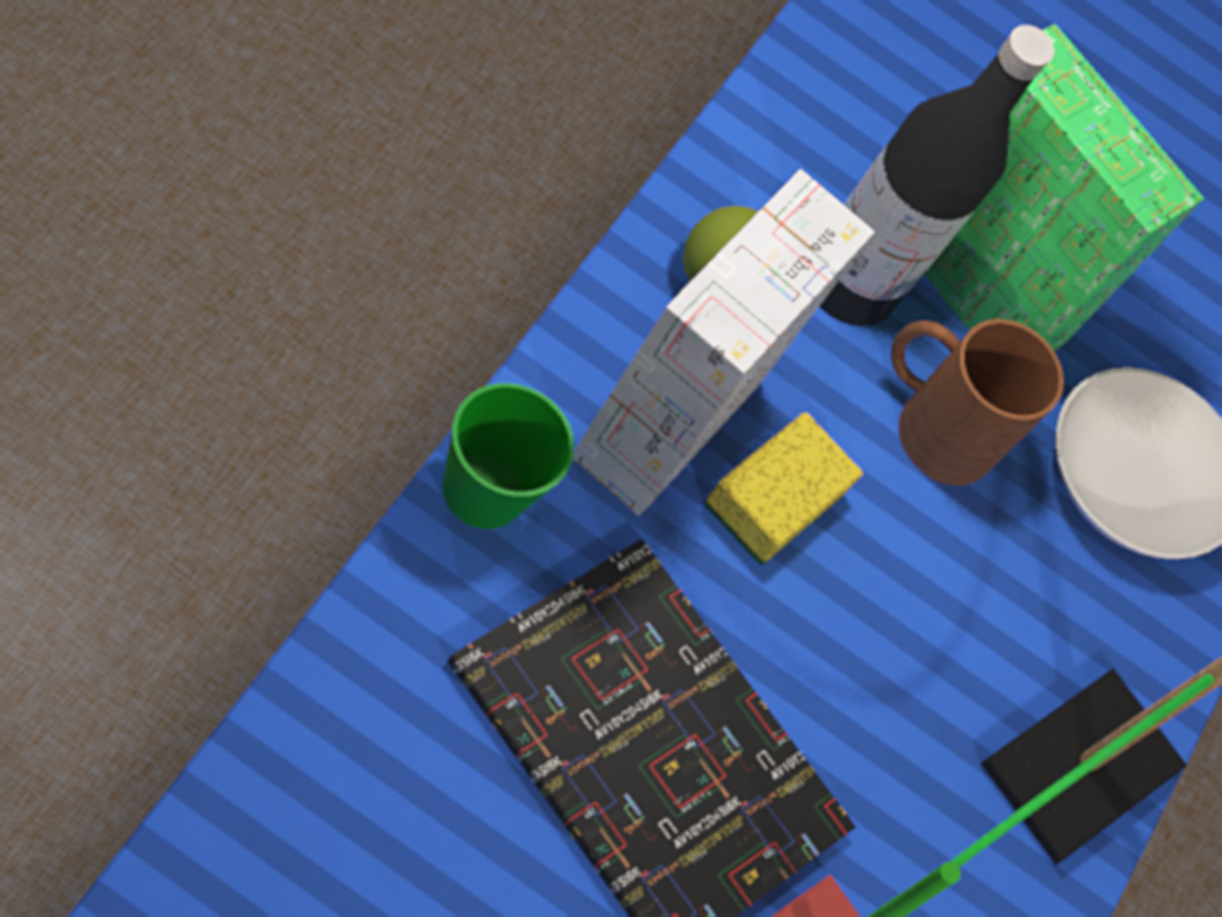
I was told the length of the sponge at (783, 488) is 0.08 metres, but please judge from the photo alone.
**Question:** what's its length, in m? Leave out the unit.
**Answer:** 0.1

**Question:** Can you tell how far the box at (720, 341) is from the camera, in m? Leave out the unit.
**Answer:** 1.42

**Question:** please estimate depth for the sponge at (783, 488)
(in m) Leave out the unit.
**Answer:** 1.6

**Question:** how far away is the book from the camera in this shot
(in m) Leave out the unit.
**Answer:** 1.51

